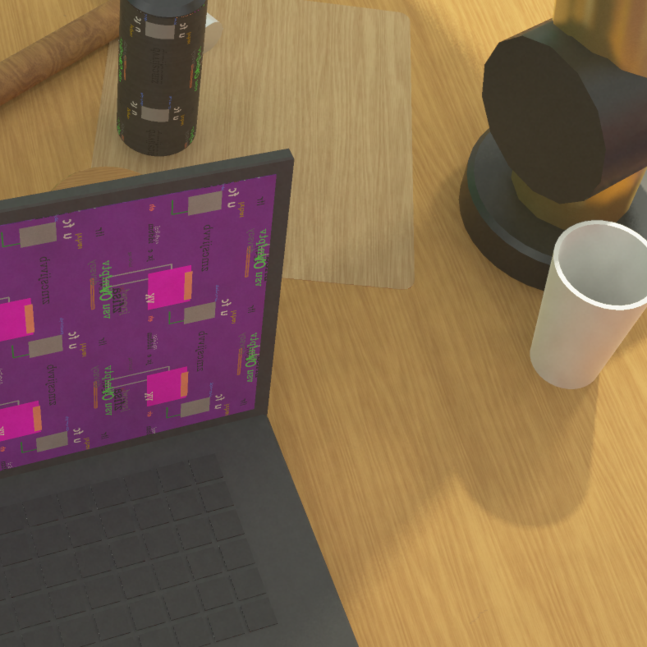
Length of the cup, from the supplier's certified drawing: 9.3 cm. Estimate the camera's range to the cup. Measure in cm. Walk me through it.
Actual span ~ 9.3 cm (your figure)
Edges: (578, 387), (617, 224)
Span in pixels = sqrt((617 - 578)**2 + (387 - 224)**2) = 168 px
Focal length ~ 1520 px
Distance from the camera = focal length * actual span / span in pixels = 1520 * 9.3 / 168 = 84.1 cm
